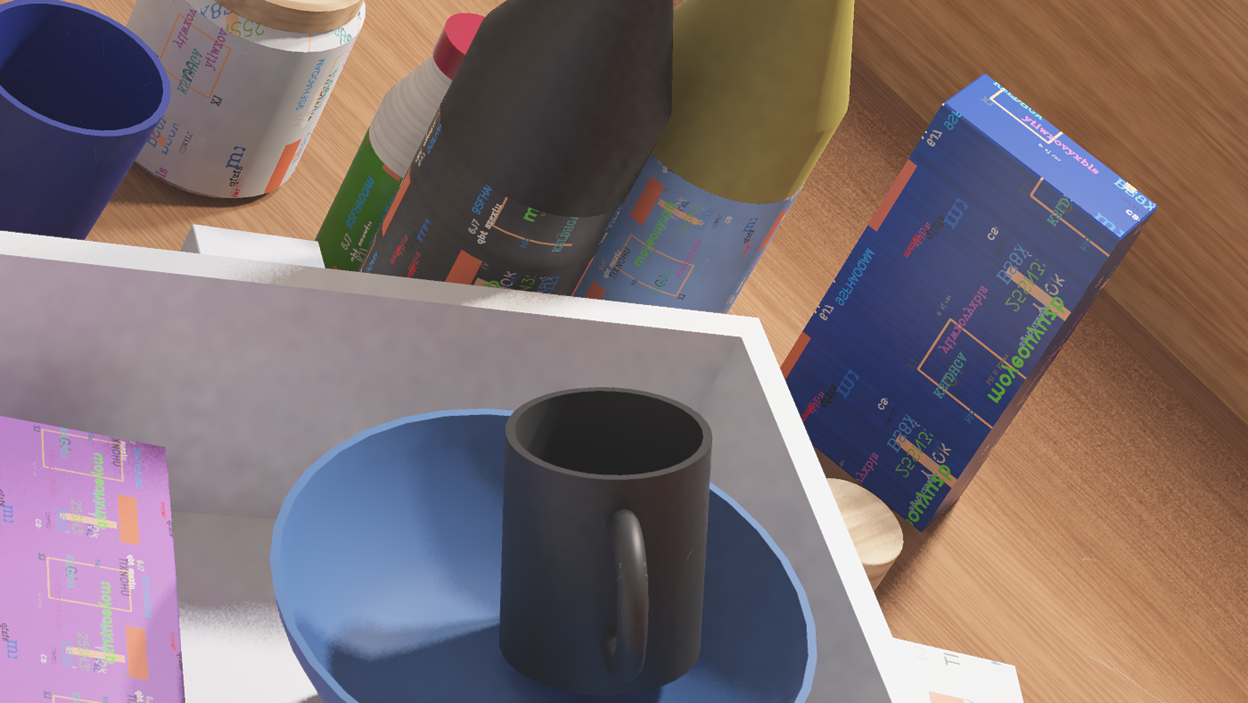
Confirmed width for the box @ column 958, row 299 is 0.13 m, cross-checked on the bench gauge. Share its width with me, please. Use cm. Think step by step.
Real size = 13.0 cm (given)
No estimate is needed, so the answer is 13.0 cm.
